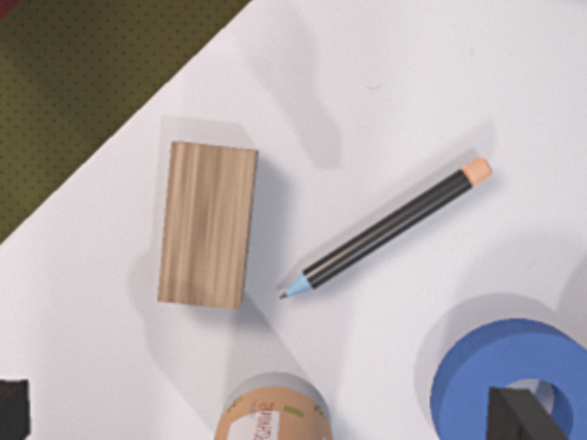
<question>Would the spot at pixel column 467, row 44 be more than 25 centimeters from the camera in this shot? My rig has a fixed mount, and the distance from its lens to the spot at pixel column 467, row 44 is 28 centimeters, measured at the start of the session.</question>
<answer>yes</answer>
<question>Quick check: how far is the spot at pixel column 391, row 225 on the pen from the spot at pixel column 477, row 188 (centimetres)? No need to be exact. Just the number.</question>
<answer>4</answer>
